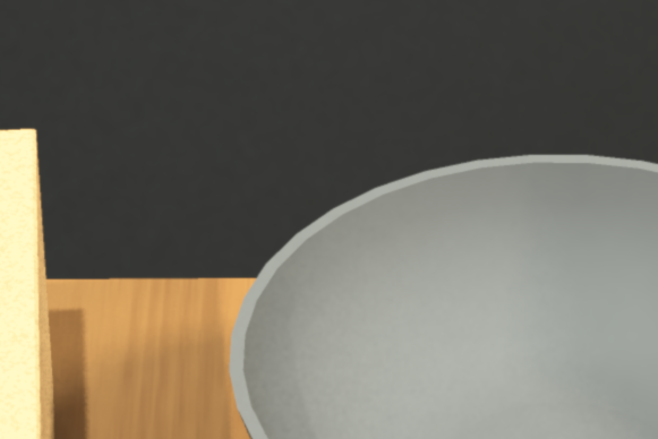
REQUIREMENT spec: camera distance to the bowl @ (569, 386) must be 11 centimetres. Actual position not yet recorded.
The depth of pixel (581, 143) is 122 centimetres.
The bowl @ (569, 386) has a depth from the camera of 88 centimetres.
